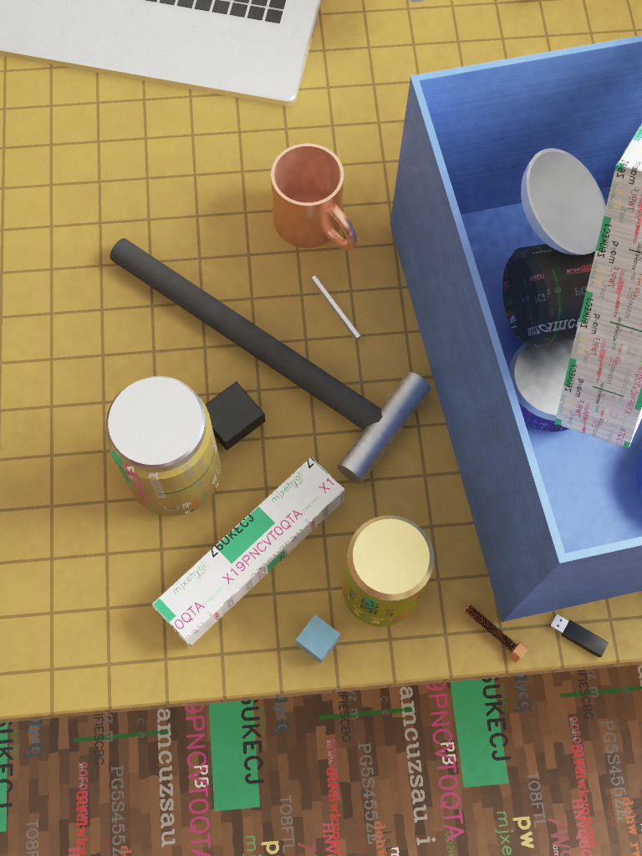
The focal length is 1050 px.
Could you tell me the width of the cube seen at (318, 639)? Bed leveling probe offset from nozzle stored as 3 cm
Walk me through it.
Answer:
Depth ~ 86.7 cm
Endpoints: (304, 629), (330, 649)
Size in pixels = sqrt((330 - 304)**2 + (649 - 629)**2) = 33 px
True size = depth * size in pixels / focal length = 86.7 * 33 / 1050 = 2.7 cm
